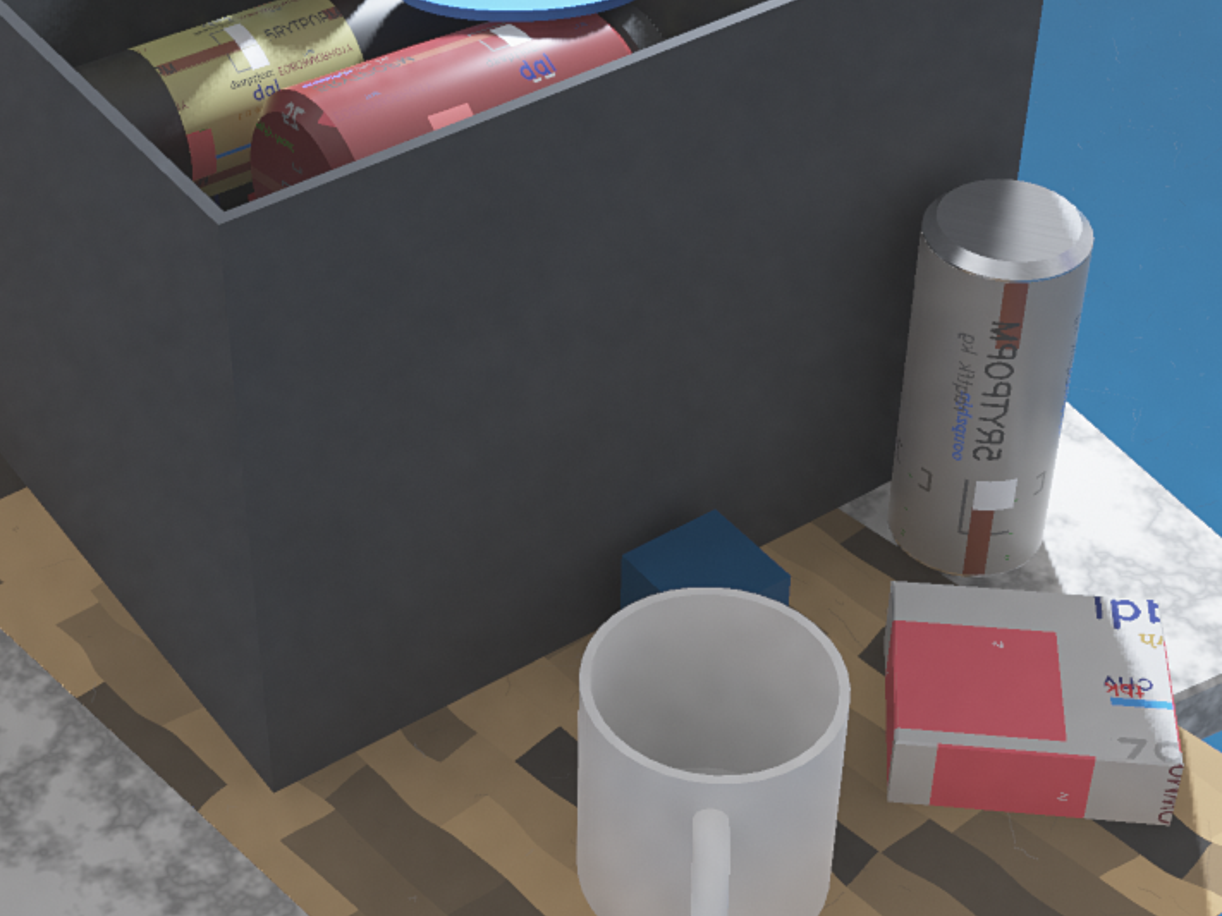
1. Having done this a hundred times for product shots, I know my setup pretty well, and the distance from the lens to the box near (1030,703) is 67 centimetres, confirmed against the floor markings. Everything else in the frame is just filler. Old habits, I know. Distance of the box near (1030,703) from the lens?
67 centimetres
